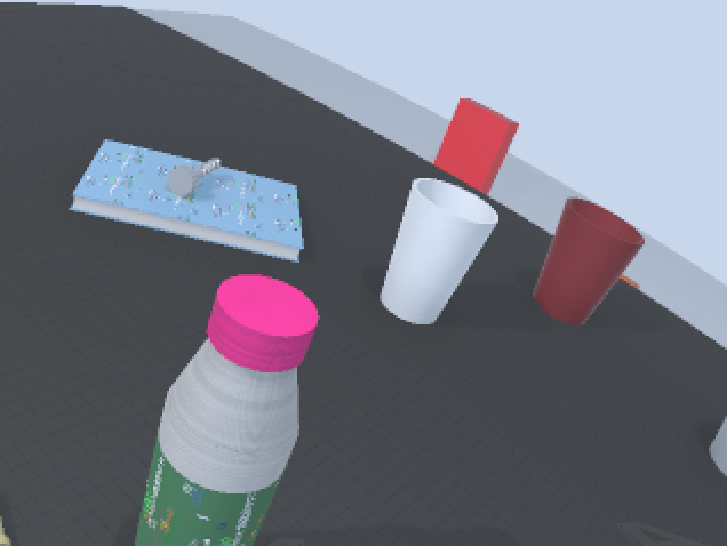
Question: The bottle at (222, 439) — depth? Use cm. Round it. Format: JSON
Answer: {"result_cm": 19}

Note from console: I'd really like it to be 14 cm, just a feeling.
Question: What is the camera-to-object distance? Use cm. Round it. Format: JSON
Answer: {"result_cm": 19}

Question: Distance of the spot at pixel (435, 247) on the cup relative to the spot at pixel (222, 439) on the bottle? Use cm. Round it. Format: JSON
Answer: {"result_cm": 30}

